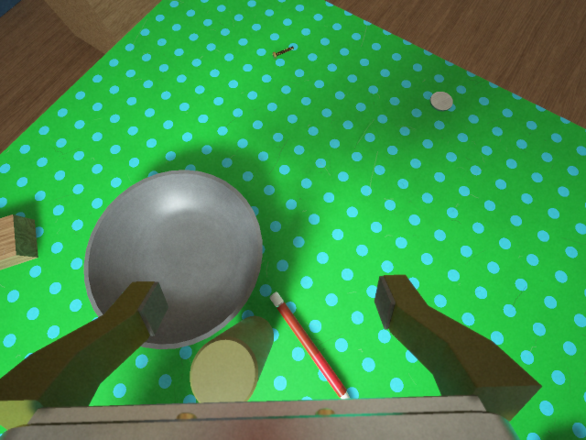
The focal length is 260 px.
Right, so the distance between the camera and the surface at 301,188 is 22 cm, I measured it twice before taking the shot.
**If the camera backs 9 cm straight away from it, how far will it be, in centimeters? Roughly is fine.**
31 cm

